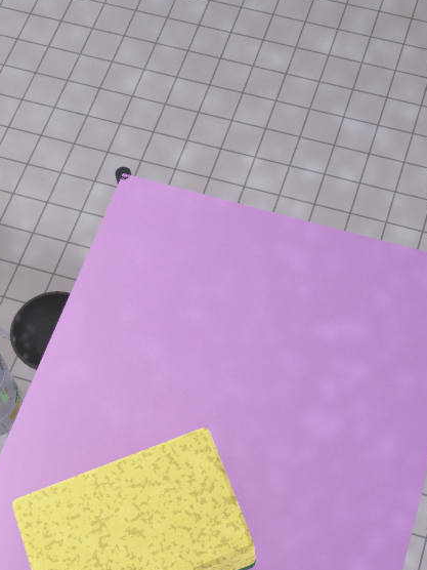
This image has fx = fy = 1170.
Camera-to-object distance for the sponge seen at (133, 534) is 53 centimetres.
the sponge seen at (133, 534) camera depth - 53 centimetres.
